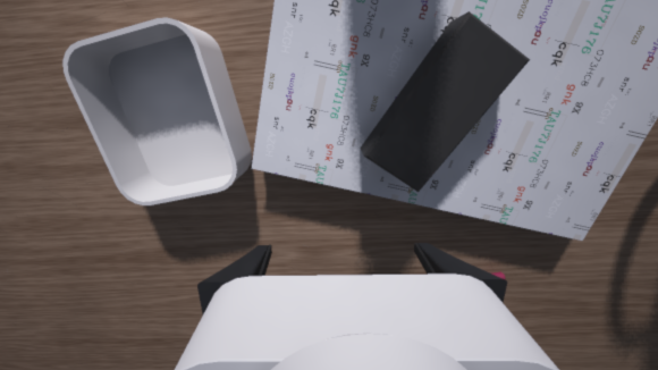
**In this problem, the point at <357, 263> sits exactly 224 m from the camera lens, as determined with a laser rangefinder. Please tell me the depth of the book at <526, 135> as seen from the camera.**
167 millimetres

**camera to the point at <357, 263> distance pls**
It looks closer to 224 millimetres, so I'd double-check that 224 m.

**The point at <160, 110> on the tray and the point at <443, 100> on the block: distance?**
176 millimetres

